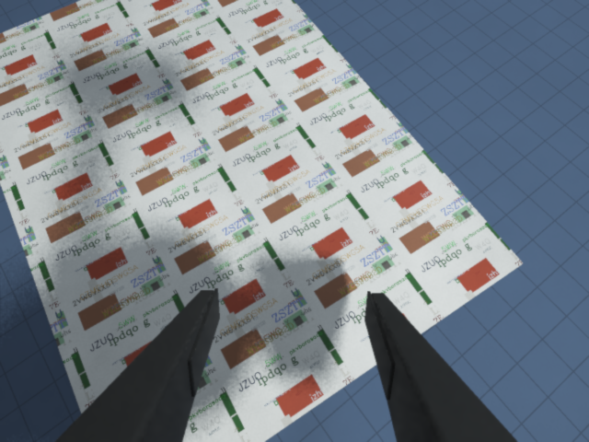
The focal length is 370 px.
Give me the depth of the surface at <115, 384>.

Around 9.2 cm.

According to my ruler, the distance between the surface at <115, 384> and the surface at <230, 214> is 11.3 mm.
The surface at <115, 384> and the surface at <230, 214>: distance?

That 11.3 mm doesn't fit this picture. I'd estimate 11.3 cm.

